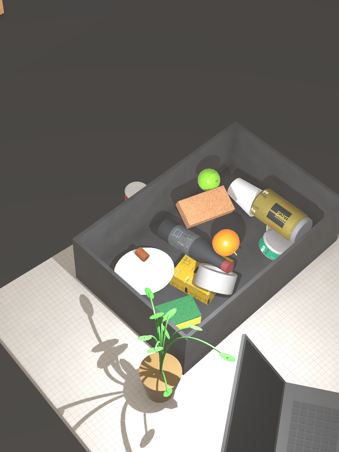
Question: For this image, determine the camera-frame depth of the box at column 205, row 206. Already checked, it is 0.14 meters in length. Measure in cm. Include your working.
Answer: True size = 14.0 cm (as stated)
Opposite edges: (180, 215), (229, 197)
Apparent size = √((229 - 180)² + (215 - 197)²) = 52 px
Focal length ≈ 870 px
Depth = focal length · true size / apparent size = 870 · 14.0 / 52 = 234.2 cm
